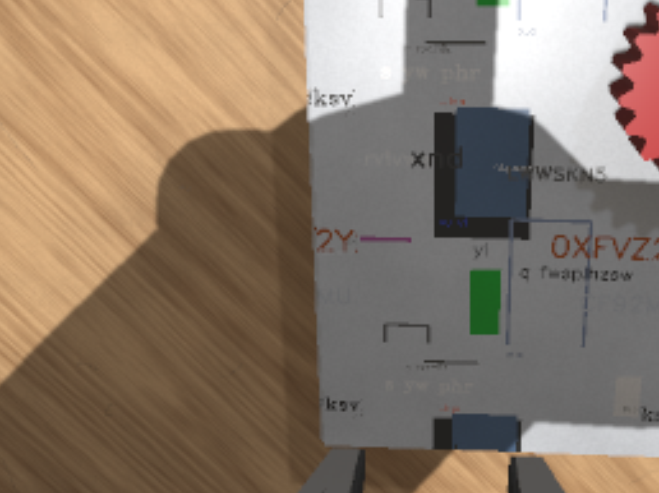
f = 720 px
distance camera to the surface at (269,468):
21.2 centimetres
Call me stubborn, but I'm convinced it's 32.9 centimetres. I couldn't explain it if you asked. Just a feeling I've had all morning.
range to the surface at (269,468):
21.2 centimetres
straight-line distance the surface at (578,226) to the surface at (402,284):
4 centimetres
